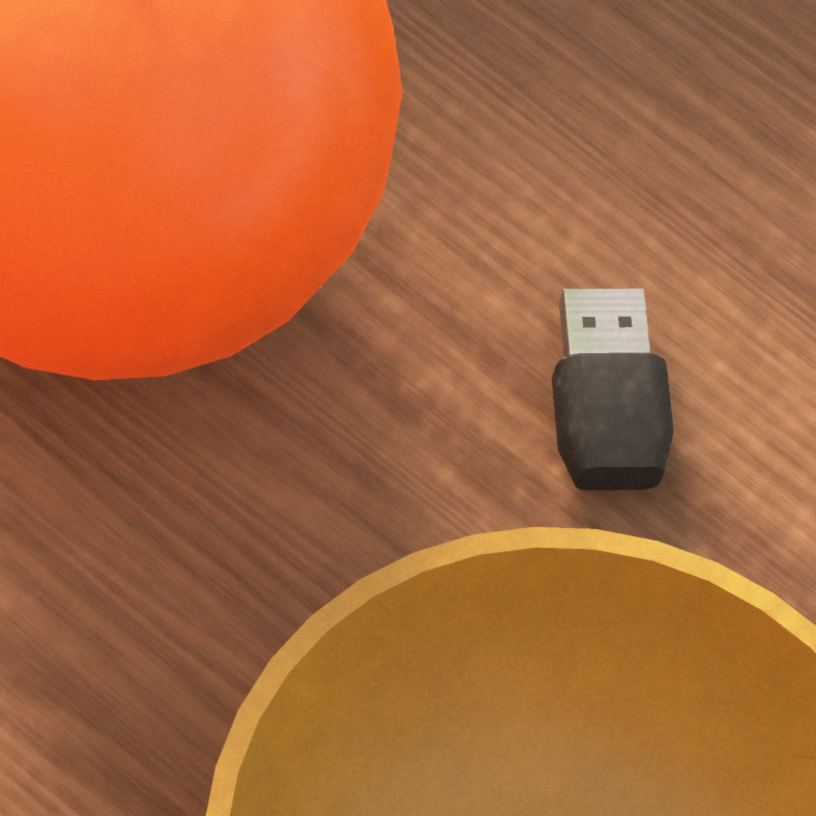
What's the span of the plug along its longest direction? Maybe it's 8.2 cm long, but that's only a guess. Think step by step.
Depth ≈ 51.9 cm
Edge pixels: (601, 288), (620, 489)
Span in the image = √((620 − 601)² + (489 − 288)²) = 202 px
Focal length ≈ 3580 px
True span = depth × span in the image ÷ focal length = 51.9 × 202 ÷ 3580 = 2.9 cm
